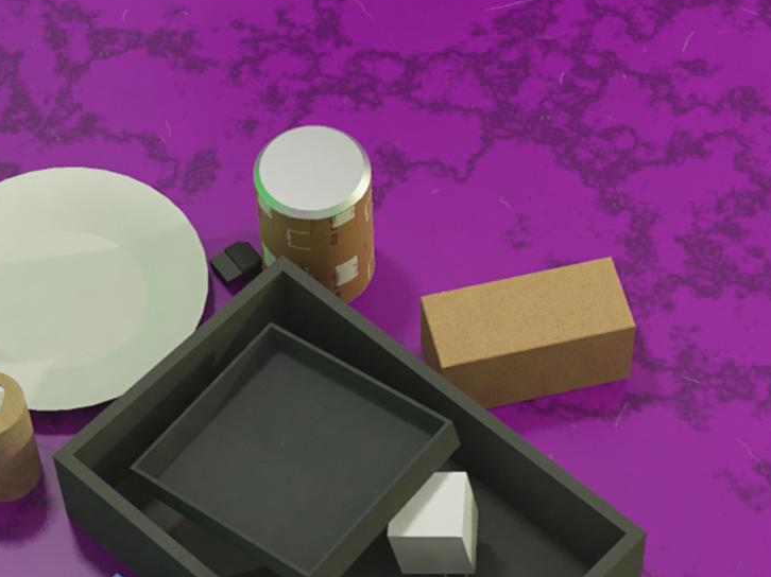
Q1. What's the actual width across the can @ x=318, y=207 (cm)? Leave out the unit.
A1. 7

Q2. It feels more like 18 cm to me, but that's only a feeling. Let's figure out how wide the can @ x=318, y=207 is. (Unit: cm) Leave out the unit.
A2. 7

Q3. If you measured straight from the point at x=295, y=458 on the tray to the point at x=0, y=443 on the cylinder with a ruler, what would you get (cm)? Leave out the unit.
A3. 18

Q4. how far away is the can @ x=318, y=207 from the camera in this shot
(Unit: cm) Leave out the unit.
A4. 164

